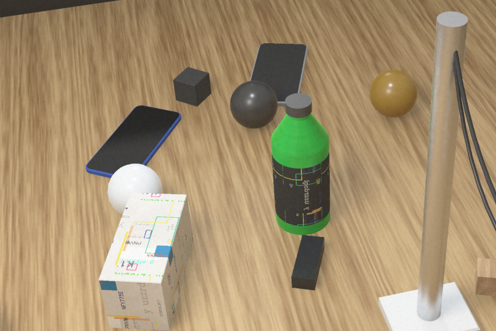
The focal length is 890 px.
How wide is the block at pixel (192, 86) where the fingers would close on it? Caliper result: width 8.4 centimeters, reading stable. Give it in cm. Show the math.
Actual size = 8.4 cm (as stated)
No estimate is needed, so the answer is 8.4 cm.
